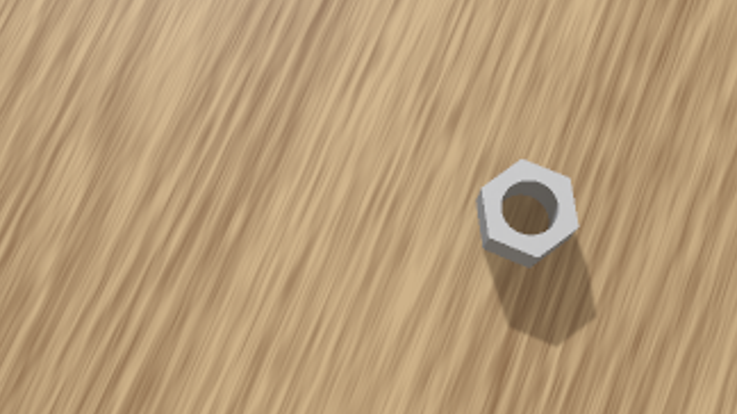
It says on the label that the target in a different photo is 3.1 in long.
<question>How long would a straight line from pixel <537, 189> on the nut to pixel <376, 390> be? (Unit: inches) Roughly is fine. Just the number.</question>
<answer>2</answer>
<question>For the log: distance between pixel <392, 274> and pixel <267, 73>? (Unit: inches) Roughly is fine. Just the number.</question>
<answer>2</answer>
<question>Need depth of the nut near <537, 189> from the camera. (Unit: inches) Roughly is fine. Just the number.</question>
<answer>6</answer>
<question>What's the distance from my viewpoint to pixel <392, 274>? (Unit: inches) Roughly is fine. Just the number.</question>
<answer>6</answer>
